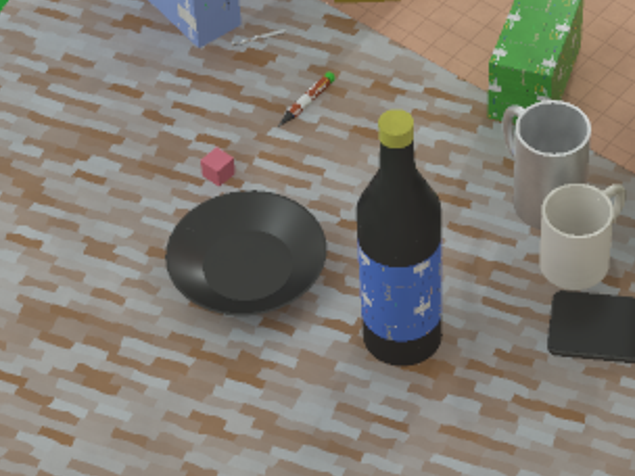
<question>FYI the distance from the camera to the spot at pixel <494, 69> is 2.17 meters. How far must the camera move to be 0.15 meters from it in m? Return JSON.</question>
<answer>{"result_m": 2.02}</answer>
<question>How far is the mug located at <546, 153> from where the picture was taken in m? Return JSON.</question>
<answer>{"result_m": 2.05}</answer>
